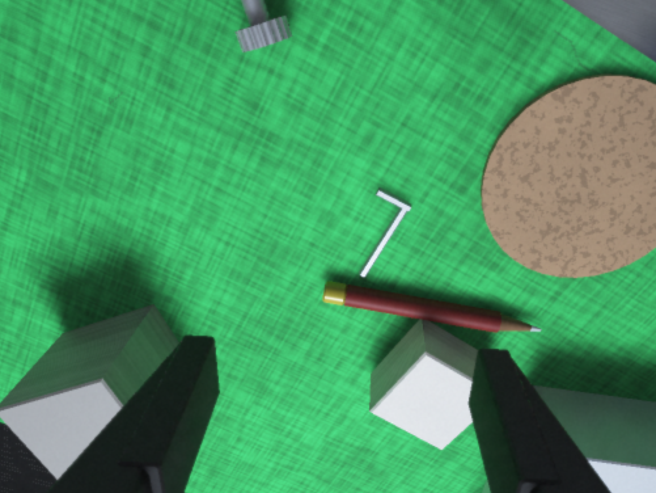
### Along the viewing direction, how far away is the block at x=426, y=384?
235 mm

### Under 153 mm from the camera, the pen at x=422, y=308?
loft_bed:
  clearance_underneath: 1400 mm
no

